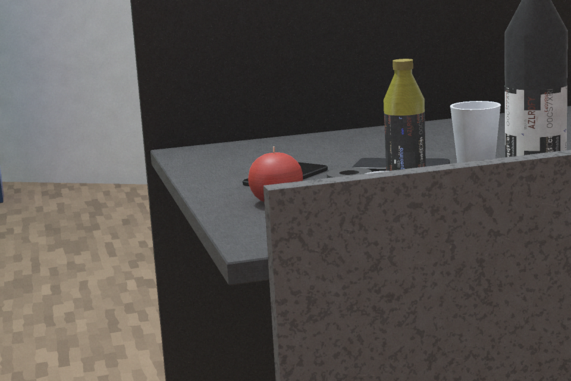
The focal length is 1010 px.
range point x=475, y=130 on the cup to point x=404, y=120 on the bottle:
0.12 m
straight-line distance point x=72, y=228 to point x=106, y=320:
1.12 m
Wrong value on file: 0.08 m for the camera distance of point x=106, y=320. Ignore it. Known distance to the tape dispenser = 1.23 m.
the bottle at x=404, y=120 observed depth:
1.52 m
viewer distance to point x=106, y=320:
3.13 m
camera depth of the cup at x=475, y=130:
1.55 m
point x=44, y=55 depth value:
4.87 m
